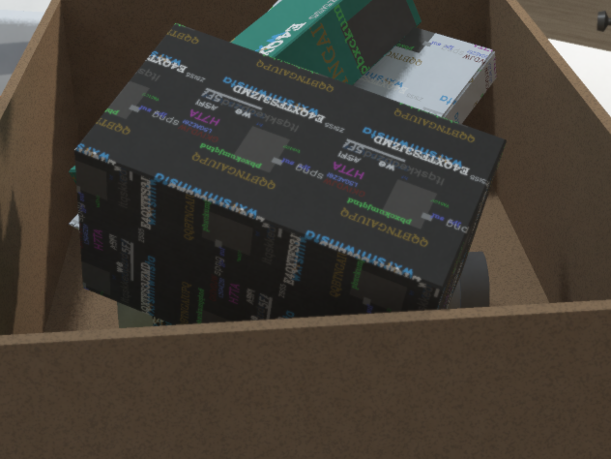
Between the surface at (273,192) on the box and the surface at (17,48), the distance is 636 mm.
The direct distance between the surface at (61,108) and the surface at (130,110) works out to 285 mm.
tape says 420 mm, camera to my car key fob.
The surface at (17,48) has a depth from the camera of 933 mm.
